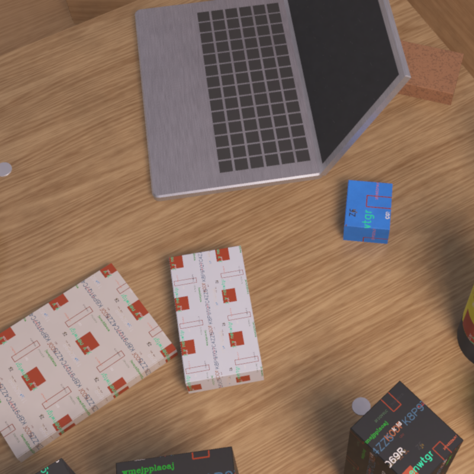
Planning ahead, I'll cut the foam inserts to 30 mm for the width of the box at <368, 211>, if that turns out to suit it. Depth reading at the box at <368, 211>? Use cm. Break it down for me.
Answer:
True size: about 5.2 cm
Edges: (345, 209), (390, 213)
Apparent size = sqrt((390 - 345)^2 + (213 - 209)^2) = 45 px
Focal length: about 890 px
Distance from the camera = focal length * true size / apparent size = 890 * 5.2 / 45 = 102.8 cm
